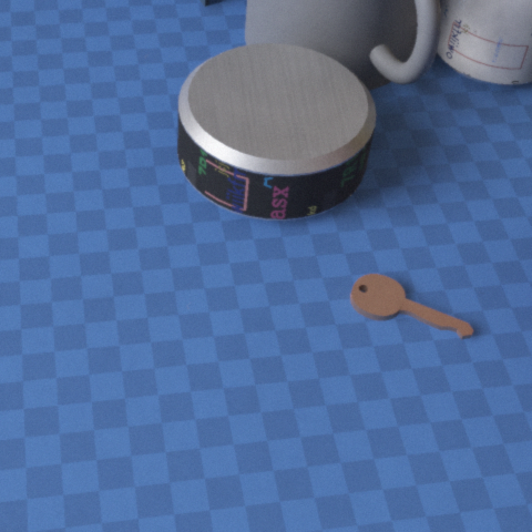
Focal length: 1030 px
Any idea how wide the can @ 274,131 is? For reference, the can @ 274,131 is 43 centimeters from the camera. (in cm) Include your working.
Distance from the camera = 43.0 cm (from the question)
Edges: (177, 131), (372, 131)
Size in the image = 372 - 177 = 195 px
Real size = distance from the camera × size in the image / focal length = 43.0 × 195 / 1030 = 8.1 cm
